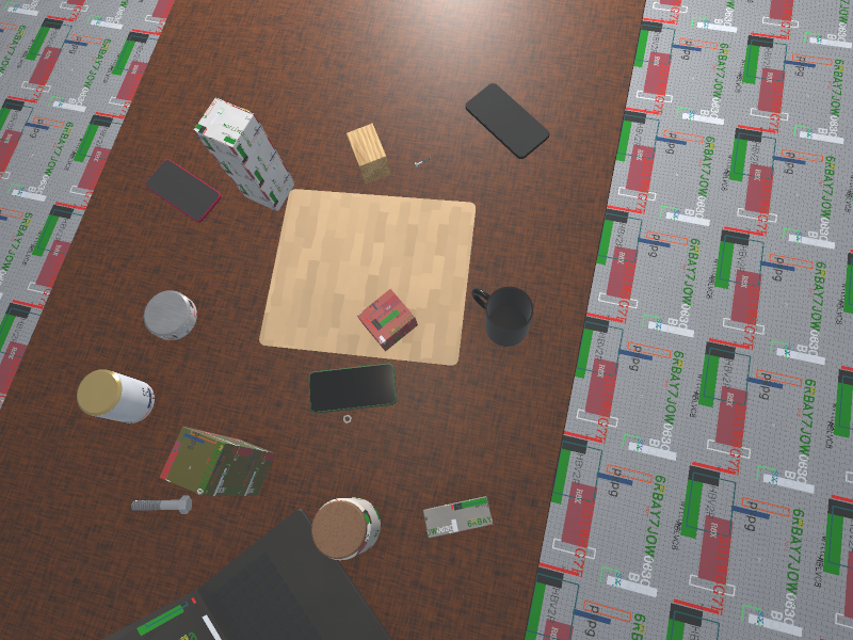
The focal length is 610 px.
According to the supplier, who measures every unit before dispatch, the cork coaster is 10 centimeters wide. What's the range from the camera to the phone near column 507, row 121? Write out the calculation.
Real size ~ 7.8 cm
Edge pixels: (494, 134), (521, 105)
Size in the image = sqrt((521 - 494)**2 + (134 - 105)**2) = 40 px
Depth = focal length * real size / size in the image = 610 * 7.8 / 40 = 119.0 cm
